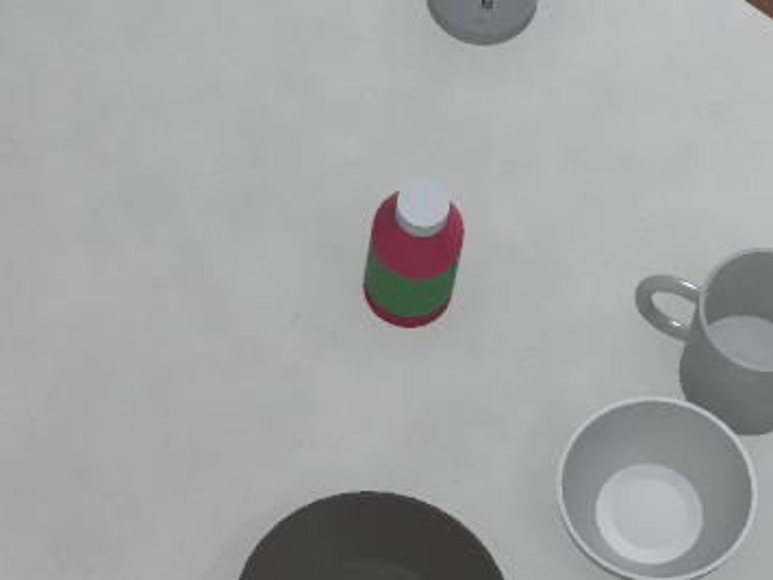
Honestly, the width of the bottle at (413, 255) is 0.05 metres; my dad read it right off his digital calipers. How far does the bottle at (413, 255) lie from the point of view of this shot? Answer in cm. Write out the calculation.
True size ≈ 5.0 cm (as stated)
Endpoints: (371, 244), (456, 262)
Size in pixels = sqrt((456 - 371)^2 + (262 - 244)^2) = 87 px
Focal length ≈ 5430 px
Distance from the camera = focal length * true size / size in pixels = 5430 * 5.0 / 87 = 312.1 cm
